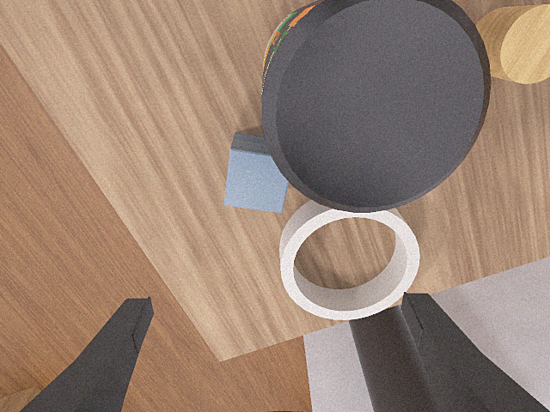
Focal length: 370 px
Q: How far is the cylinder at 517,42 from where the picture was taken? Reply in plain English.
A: About 17.9 centimetres from the camera.
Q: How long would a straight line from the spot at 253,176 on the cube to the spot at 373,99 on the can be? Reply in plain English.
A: About 11.1 centimetres, straight-line.
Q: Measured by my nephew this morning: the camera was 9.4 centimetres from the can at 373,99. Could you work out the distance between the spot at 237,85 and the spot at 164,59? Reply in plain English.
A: 4 centimetres
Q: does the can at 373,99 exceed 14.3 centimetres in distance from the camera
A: No.
